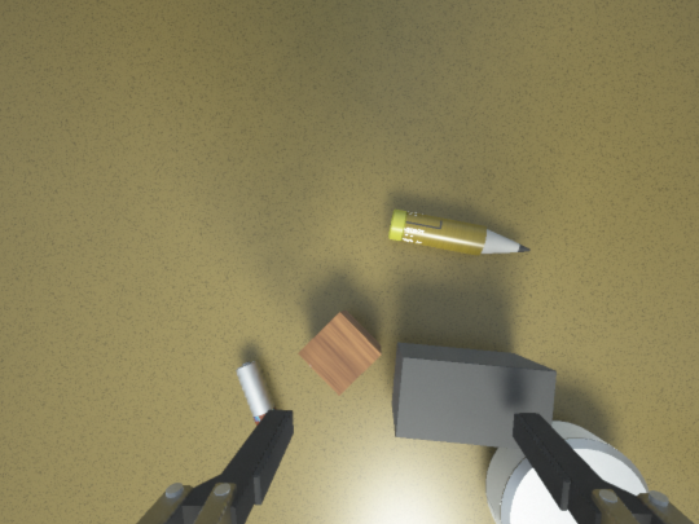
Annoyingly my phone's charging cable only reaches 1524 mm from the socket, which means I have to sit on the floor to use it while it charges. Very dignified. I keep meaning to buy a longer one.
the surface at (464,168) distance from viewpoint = 218 mm
